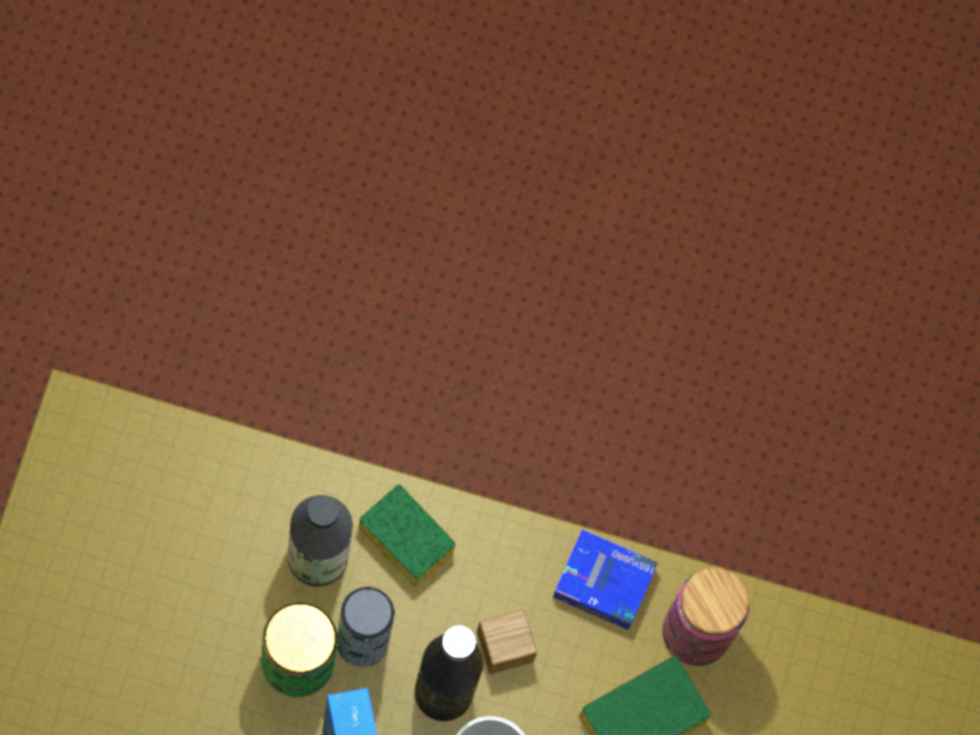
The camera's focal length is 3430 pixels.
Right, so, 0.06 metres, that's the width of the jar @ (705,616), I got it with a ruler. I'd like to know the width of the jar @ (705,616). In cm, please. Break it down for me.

Actual size ≈ 6.0 cm, as given
There's nothing to calculate: the width is 6.0 cm.
